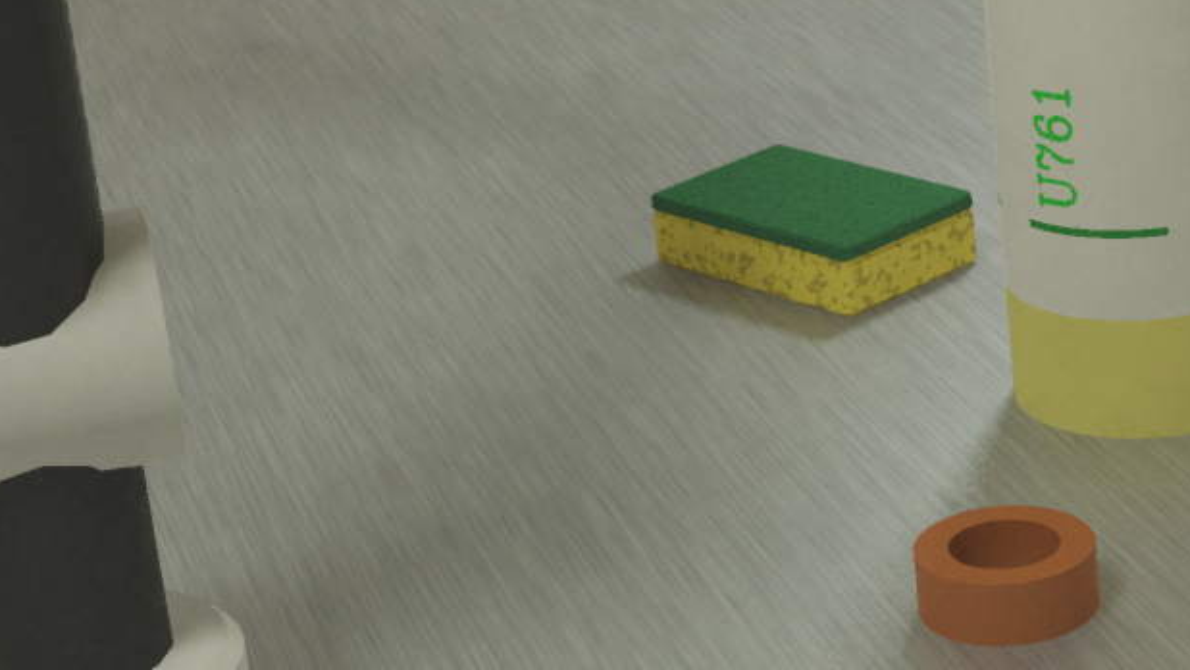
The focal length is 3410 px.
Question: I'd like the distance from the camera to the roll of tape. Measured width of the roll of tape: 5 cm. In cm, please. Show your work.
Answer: Real size ≈ 5.0 cm (your figure)
Opposite edges: (918, 584), (1096, 567)
Size in pixels = √((1096 - 918)² + (584 - 567)²) = 179 px
Distance from the camera = focal length × real size / size in pixels = 3410 × 5.0 / 179 = 95.3 cm
